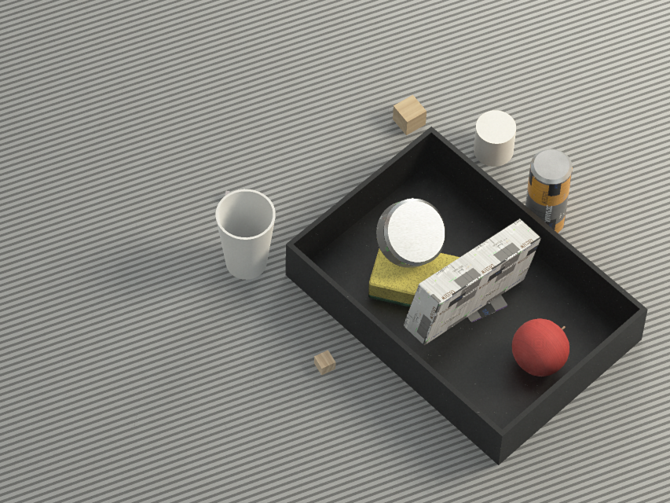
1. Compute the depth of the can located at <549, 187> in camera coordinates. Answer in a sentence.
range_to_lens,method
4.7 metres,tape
The can located at <549, 187> has a depth from the camera of 4.7 metres.
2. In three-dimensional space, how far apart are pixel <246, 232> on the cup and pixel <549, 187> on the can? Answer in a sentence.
The distance from pixel <246, 232> on the cup to pixel <549, 187> on the can is 0.48 metres.
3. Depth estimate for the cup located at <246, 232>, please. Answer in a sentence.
Along the camera's viewing axis, the cup located at <246, 232> is 4.78 metres out.
